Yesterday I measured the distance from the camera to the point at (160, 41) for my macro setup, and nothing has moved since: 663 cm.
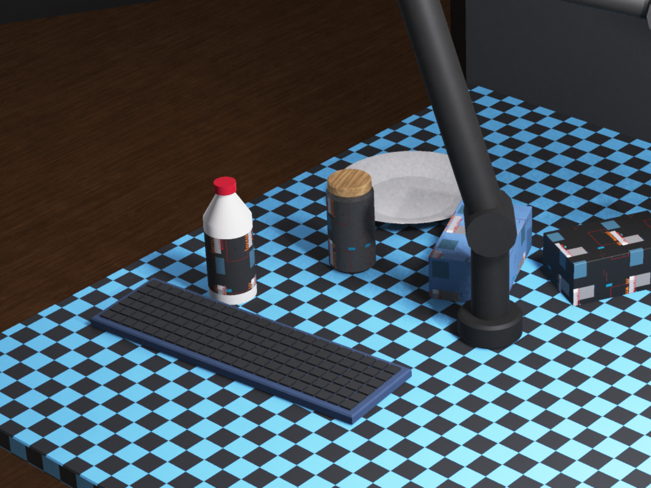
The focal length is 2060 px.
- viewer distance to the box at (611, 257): 312 cm.
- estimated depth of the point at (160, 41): 663 cm.
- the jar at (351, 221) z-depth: 319 cm.
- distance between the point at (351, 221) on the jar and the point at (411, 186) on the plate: 32 cm.
